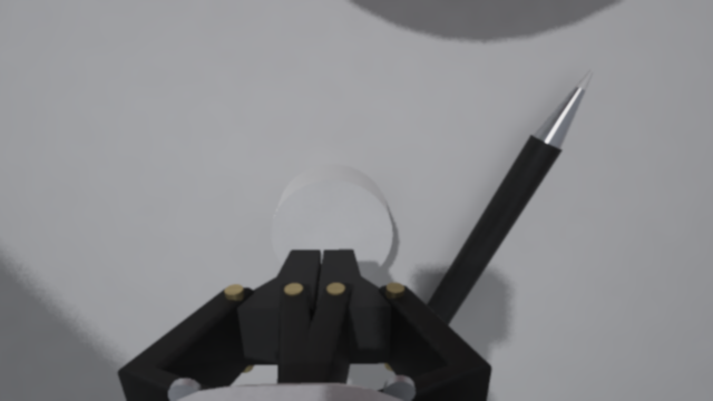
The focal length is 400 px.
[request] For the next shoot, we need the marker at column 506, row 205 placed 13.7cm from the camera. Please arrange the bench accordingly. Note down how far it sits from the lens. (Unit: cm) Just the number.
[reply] 17.2
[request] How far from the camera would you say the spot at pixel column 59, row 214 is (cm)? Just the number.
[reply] 18
